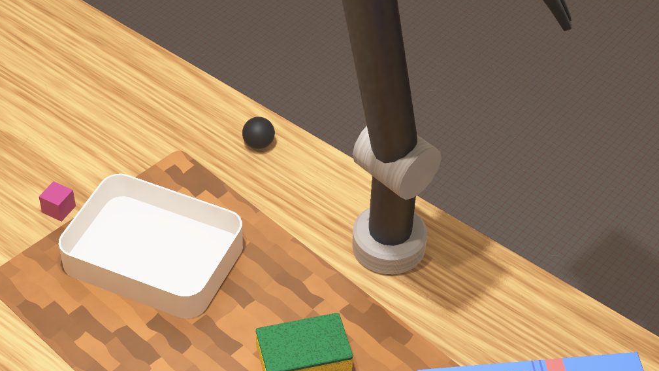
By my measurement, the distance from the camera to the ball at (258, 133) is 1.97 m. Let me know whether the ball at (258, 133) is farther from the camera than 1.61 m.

Yes.

